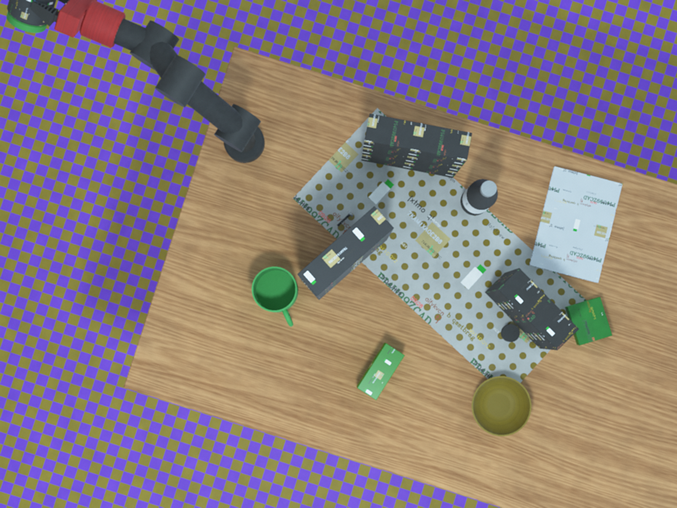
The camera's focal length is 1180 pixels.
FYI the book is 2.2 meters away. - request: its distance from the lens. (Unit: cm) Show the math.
Depth = 220.0 cm (given)
No estimate is needed, so the answer is 220.0 cm.
